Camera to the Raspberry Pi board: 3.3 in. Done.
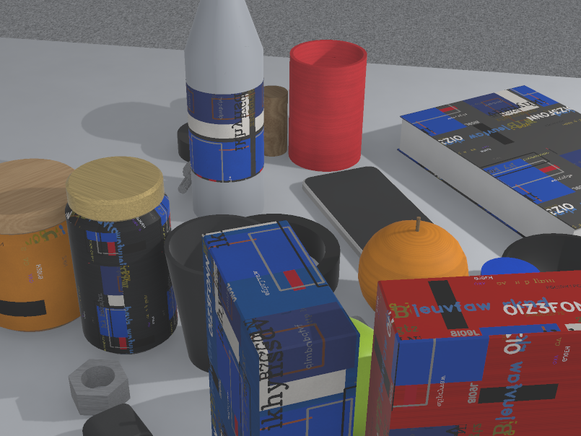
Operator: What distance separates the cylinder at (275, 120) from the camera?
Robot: 31 in
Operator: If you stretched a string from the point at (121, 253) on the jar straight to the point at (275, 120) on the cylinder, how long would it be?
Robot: 12 in
